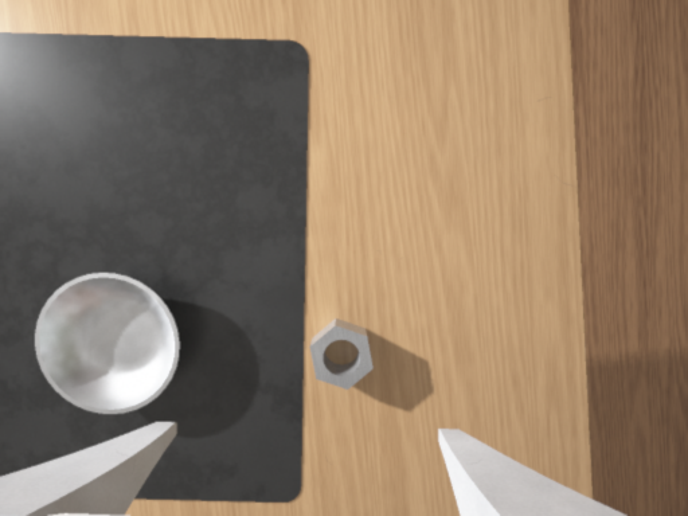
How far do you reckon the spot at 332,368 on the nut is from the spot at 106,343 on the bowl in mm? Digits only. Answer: 160
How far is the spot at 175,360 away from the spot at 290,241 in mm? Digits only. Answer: 109
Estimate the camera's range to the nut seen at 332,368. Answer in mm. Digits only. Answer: 248
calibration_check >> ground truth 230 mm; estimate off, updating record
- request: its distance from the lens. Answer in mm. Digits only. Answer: 230
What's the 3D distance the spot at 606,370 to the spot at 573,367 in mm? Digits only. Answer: 1079
